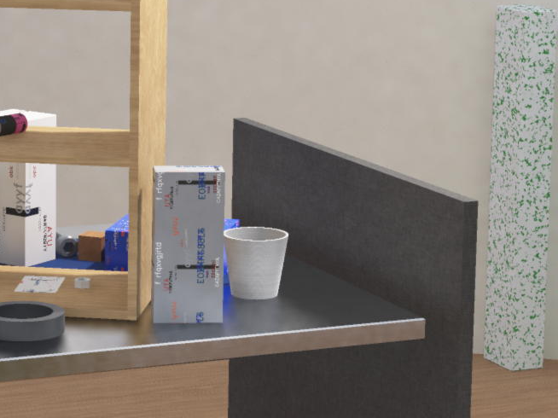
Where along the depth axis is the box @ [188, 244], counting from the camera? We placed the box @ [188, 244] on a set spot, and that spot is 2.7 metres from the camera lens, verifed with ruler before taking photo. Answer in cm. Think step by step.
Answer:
Depth ≈ 270.0 cm (from the question)
No estimate is needed, so the answer is 270.0 cm.
